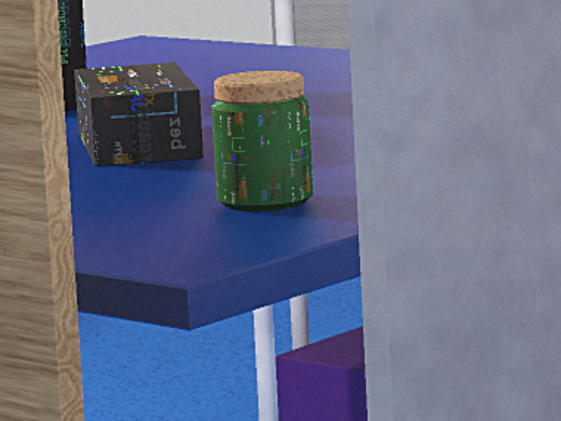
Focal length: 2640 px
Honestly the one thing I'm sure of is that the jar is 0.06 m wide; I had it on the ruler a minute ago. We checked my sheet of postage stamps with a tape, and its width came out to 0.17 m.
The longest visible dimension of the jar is 0.09 m.
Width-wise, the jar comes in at 0.06 m.
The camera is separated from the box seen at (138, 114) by 1.86 m.
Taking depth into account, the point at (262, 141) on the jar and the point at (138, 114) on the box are 0.22 m apart.
